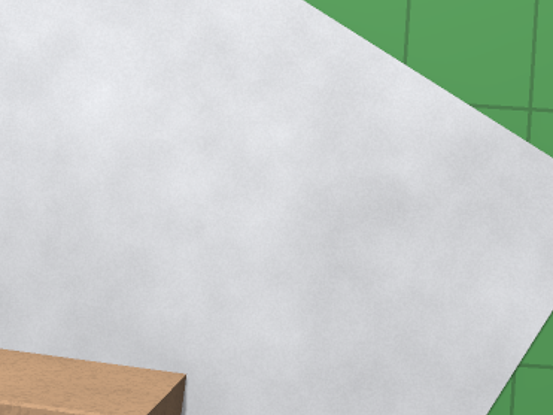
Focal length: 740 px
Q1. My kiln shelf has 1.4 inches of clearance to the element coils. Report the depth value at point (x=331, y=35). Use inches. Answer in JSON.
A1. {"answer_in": 10.4}

